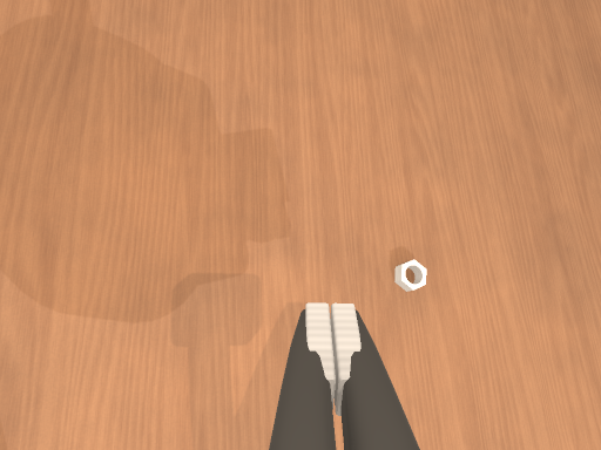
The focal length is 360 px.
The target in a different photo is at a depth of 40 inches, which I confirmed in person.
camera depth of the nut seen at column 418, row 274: 6.8 inches
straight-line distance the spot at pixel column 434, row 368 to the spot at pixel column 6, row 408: 6.7 inches
